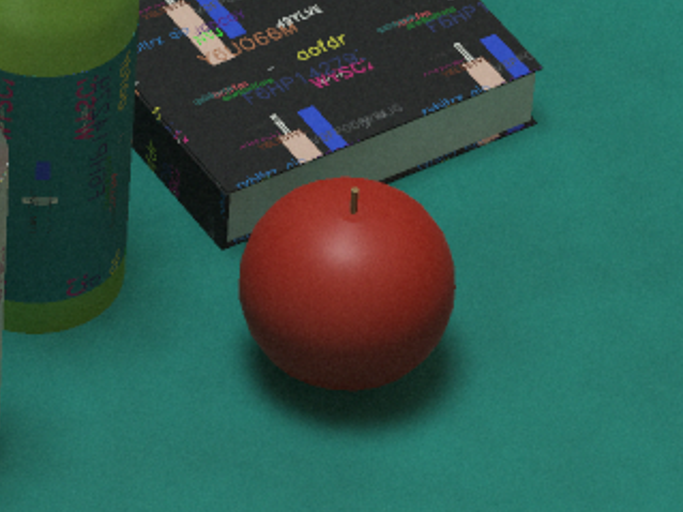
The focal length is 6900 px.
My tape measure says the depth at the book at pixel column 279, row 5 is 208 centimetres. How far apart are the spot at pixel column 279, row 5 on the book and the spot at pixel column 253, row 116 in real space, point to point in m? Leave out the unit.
0.05
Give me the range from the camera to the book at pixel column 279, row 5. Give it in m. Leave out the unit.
2.08
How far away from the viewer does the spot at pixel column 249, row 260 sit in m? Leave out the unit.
1.98
